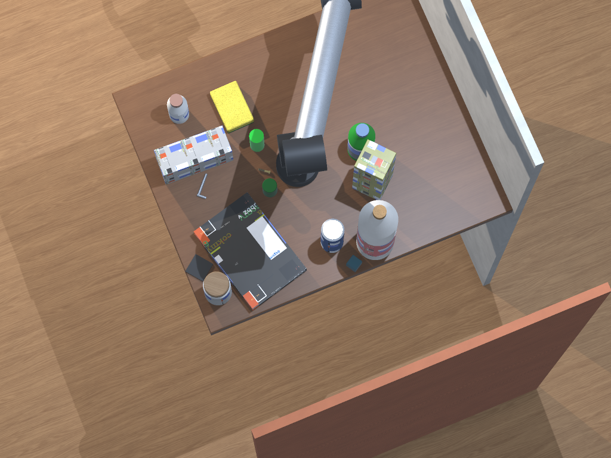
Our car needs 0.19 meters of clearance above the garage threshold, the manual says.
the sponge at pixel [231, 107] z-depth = 4.83 meters
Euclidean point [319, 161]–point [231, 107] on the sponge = 0.62 meters
